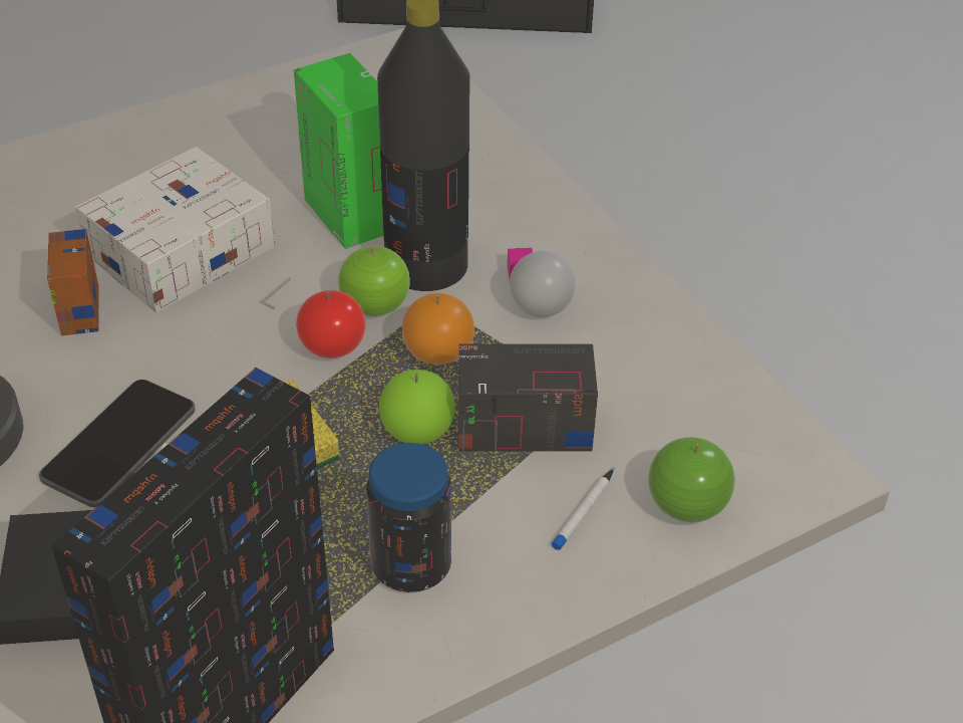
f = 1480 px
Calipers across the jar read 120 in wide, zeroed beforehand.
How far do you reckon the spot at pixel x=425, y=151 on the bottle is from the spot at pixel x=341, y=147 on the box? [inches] Estimated: 4.7 in.
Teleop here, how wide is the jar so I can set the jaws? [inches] About 2.6 in, going by the photo. Is 120 in a typo?
